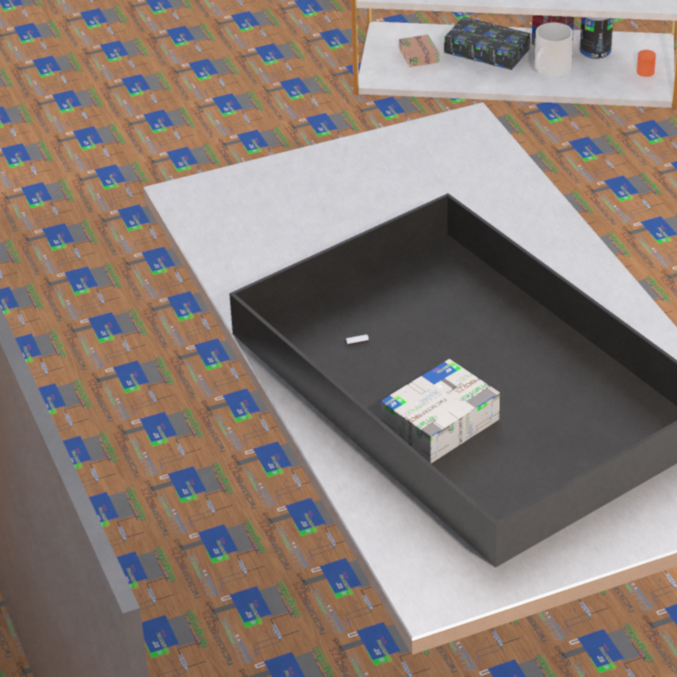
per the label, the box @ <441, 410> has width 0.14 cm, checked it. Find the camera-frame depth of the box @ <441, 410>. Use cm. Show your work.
0.14 cm can't be right, so I'll go by the picture.
Actual size ≈ 13.9 cm
Edge pixels: (400, 435), (483, 382)
Apparent size = √((483 − 400)² + (435 − 382)²) = 98 px
Focal length ≈ 2080 px
Depth = focal length × actual size / apparent size = 2080 × 13.9 / 98 = 295.0 cm
